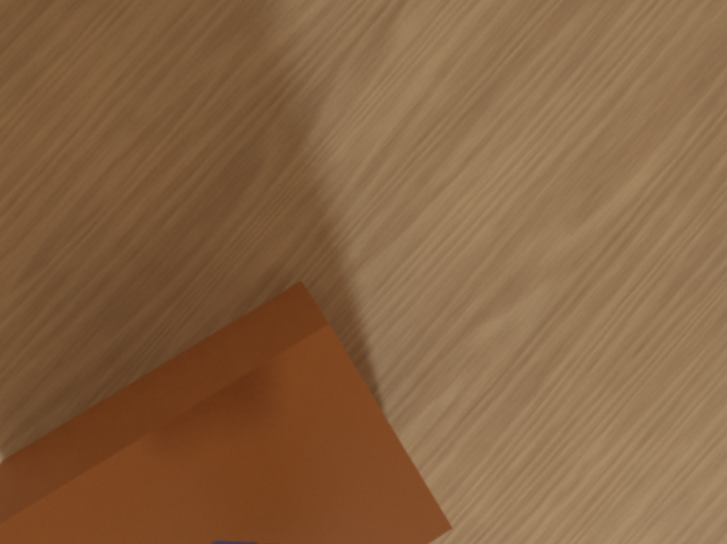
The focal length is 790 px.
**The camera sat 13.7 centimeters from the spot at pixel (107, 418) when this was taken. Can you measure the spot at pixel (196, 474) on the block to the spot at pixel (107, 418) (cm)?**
I get 3.4 centimeters.

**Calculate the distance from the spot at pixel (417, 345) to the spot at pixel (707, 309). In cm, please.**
It comes to 6.7 centimeters.

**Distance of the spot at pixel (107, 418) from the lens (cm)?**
That's given as 13.7 centimeters.

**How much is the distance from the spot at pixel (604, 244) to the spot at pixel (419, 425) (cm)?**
I get 5.7 centimeters.

